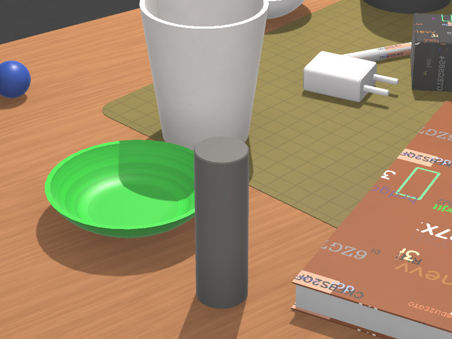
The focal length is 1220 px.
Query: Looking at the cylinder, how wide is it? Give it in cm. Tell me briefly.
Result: For the cylinder, the width is 2.6 cm.
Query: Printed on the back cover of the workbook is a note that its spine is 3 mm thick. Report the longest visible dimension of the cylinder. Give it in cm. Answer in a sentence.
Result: The overall length of the cylinder works out to 9 cm.
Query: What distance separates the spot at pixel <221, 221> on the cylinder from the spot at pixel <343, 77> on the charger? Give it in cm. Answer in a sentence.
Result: Between the spot at pixel <221, 221> on the cylinder and the spot at pixel <343, 77> on the charger, the distance is 24.9 cm.
